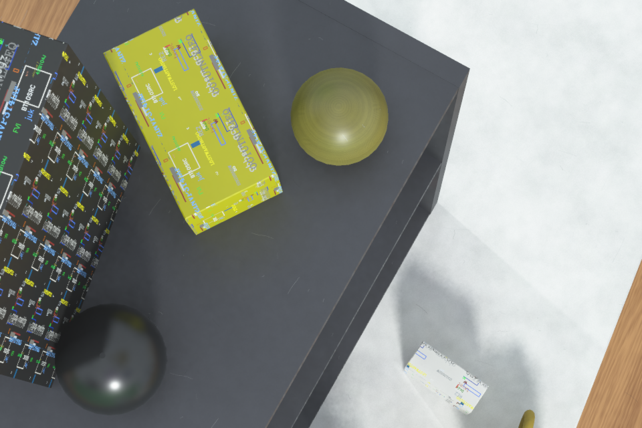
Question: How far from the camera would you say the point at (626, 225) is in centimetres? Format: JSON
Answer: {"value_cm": 176}

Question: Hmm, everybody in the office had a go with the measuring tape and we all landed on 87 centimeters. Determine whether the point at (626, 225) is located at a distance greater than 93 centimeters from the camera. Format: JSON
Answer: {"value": false}

